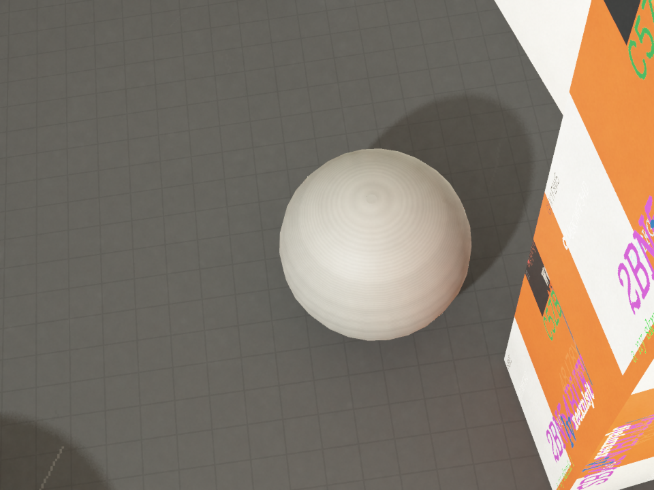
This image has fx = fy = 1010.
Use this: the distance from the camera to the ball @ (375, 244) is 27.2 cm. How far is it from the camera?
27.2 cm
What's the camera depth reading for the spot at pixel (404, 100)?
35.6 cm
